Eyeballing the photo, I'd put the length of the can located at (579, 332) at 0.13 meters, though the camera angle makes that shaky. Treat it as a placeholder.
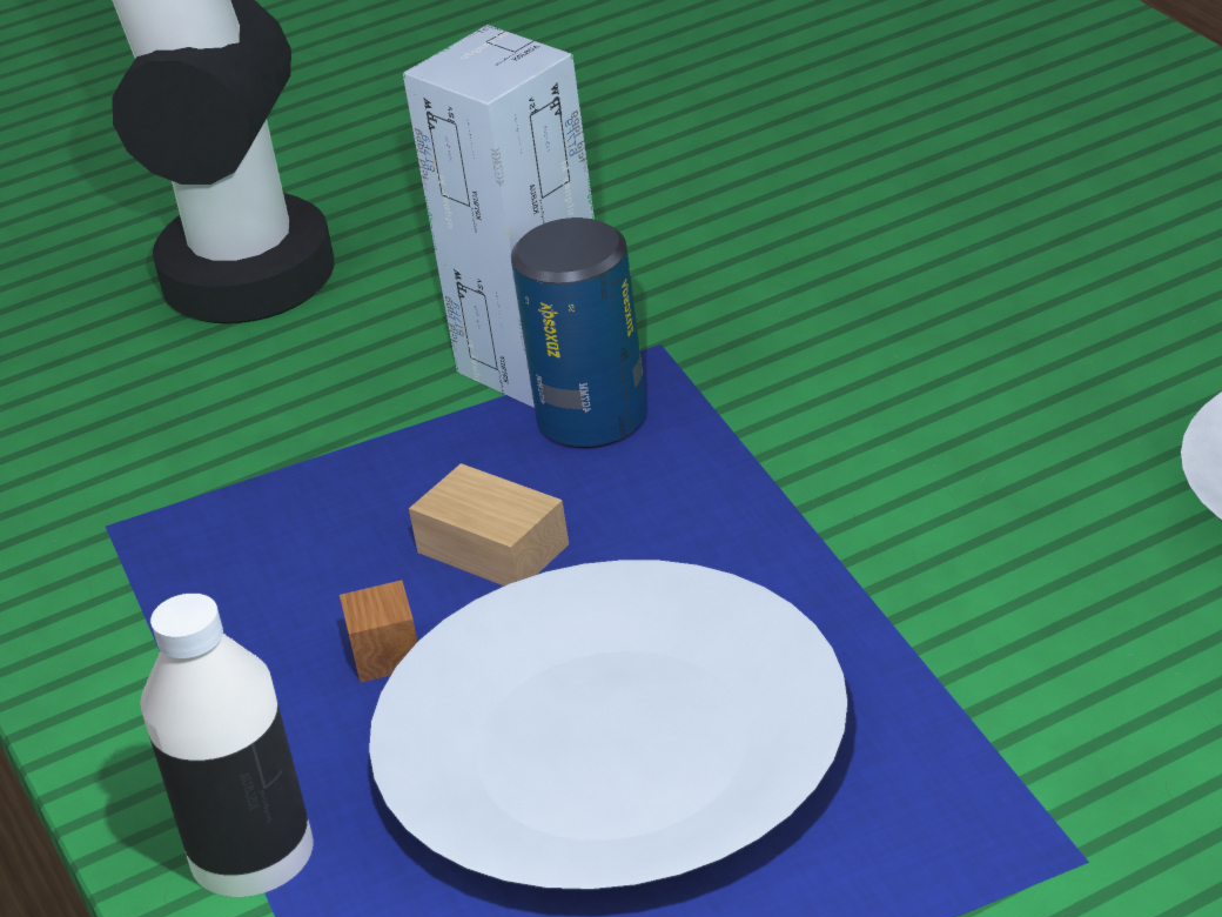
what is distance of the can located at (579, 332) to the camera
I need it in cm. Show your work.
Real size ≈ 13.3 cm
Edges: (564, 219), (593, 447)
Size in the image = √((593 − 564)² + (447 − 219)²) = 230 px
Focal length ≈ 2470 px
Distance from the camera = focal length × real size ÷ size in the image = 2470 × 13.3 ÷ 230 = 142.8 cm
